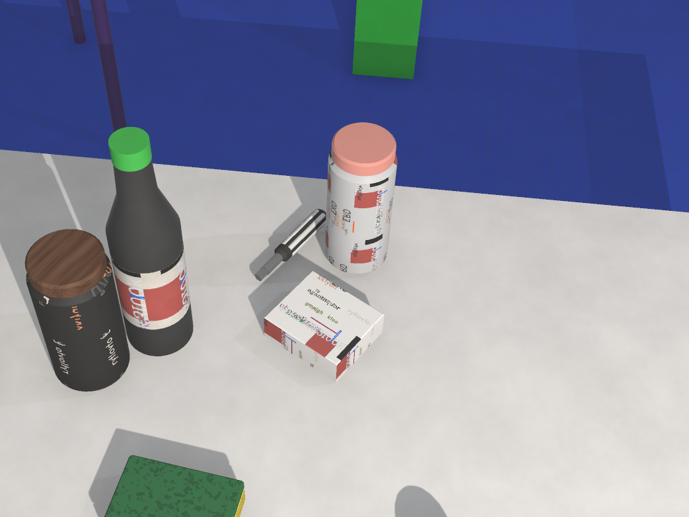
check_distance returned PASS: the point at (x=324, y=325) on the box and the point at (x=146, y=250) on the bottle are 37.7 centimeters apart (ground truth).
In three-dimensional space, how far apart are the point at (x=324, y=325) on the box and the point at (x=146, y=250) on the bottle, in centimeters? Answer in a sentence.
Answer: The stated value is 37.7 cm.
